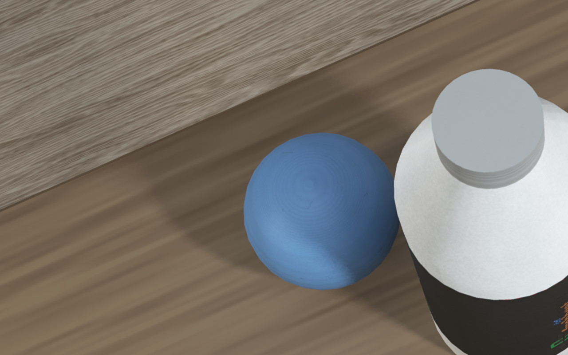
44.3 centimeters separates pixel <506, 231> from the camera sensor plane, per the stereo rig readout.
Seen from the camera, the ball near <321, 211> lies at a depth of 53.9 centimeters.
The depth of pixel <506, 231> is 44.3 centimeters.
